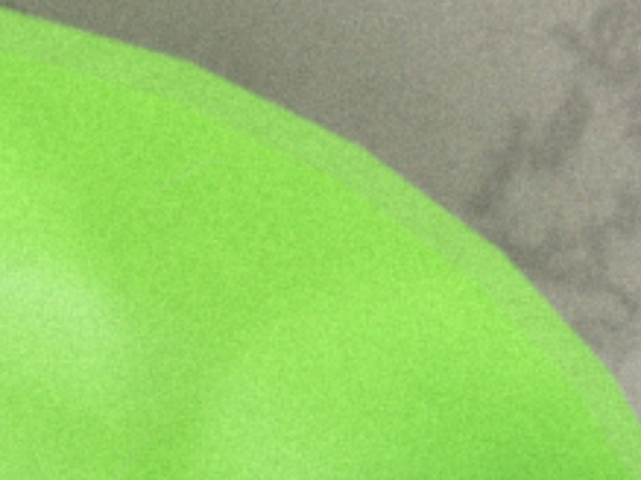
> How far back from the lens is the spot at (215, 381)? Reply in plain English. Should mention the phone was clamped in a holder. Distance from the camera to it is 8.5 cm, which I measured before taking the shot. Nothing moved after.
8.5 cm, going by the figure you gave.
